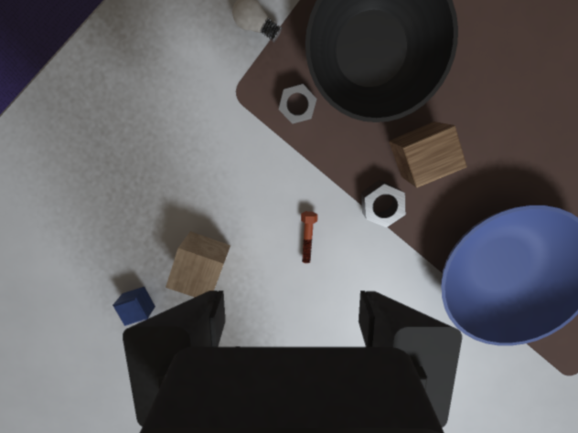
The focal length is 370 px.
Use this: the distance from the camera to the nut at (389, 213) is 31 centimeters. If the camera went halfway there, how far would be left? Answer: It works out to 15.5 centimeters.
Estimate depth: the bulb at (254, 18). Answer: 25.5 centimeters.
